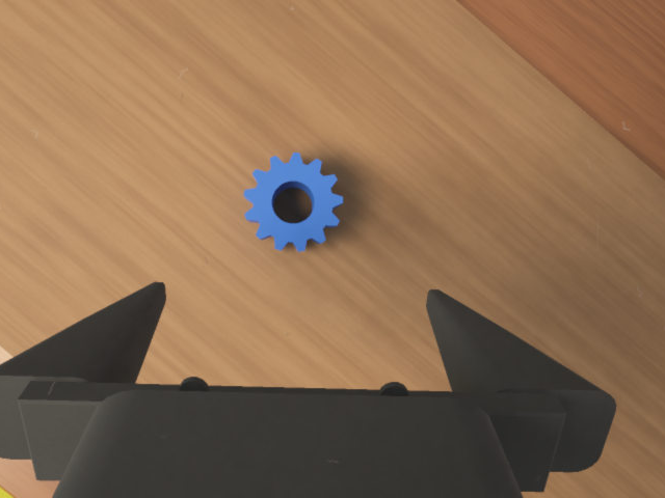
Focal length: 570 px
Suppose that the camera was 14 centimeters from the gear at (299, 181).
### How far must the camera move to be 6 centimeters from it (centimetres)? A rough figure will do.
8 centimeters.

